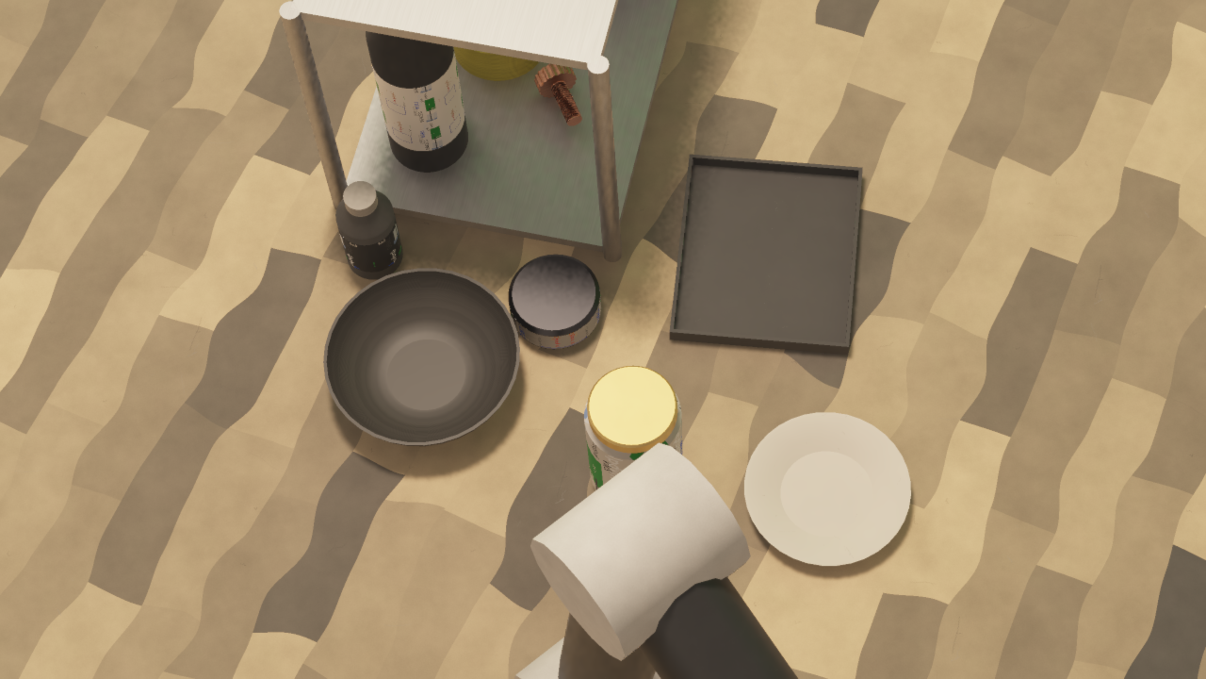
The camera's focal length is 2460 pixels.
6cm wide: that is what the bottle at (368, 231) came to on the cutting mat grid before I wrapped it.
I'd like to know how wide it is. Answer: 6cm.
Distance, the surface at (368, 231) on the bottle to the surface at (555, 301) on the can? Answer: Around 21cm.
